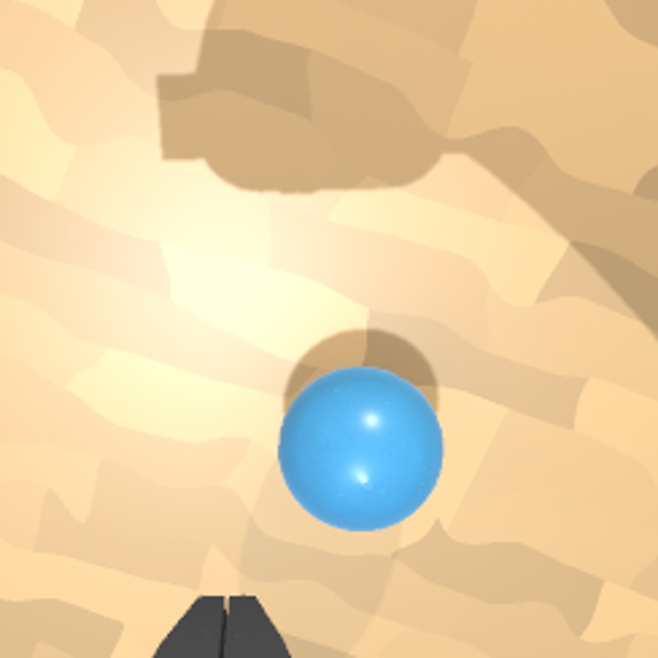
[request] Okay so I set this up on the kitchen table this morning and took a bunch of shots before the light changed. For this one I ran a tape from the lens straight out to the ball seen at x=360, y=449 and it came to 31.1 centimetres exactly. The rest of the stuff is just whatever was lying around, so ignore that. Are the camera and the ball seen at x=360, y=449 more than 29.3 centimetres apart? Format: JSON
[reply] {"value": true}
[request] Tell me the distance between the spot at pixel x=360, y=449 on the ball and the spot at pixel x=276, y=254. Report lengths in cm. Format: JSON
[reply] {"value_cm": 9}
